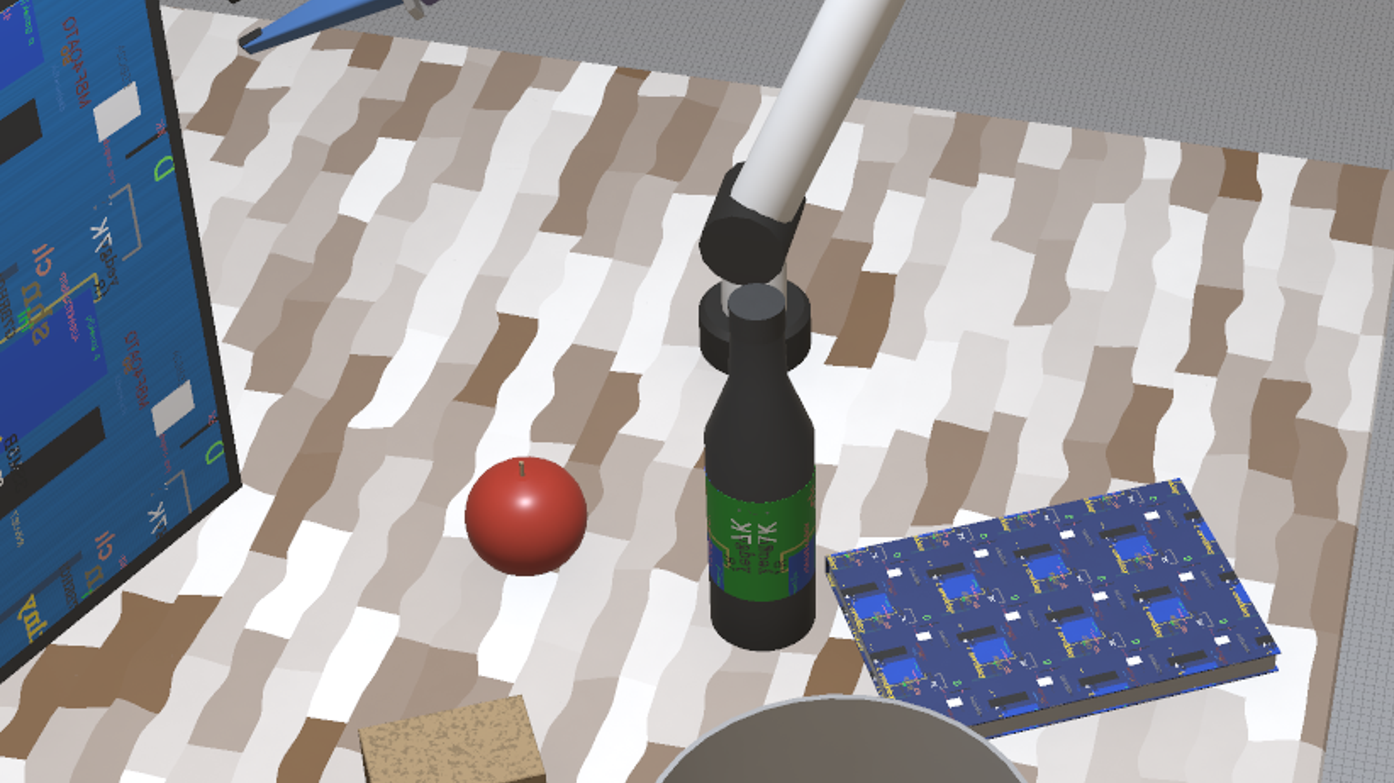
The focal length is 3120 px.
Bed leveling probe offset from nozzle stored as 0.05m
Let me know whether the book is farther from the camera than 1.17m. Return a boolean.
true
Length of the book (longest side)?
0.22m
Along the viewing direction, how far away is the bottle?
1.67m
